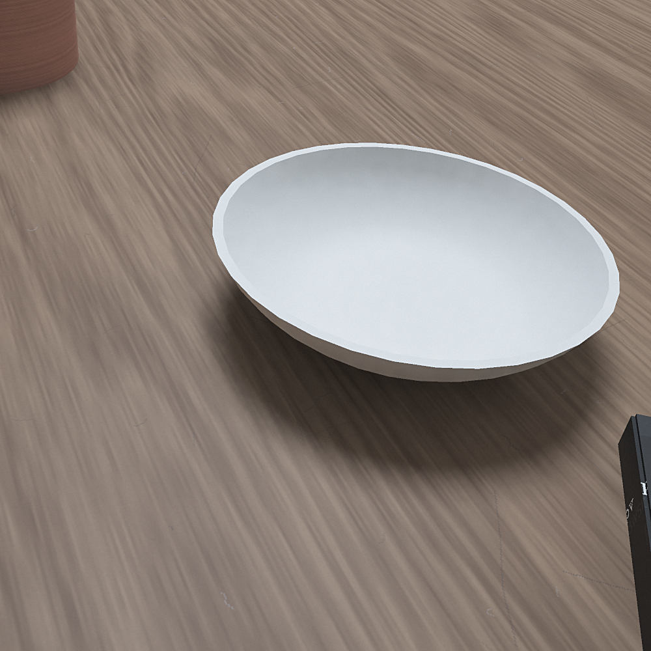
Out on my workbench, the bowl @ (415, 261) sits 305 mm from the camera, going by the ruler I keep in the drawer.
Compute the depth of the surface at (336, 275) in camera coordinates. The surface at (336, 275) has a depth from the camera of 292 mm.
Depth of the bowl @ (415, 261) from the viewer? The bowl @ (415, 261) is at a depth of 305 mm.
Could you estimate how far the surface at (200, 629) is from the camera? The camera depth at the surface at (200, 629) is 185 mm.
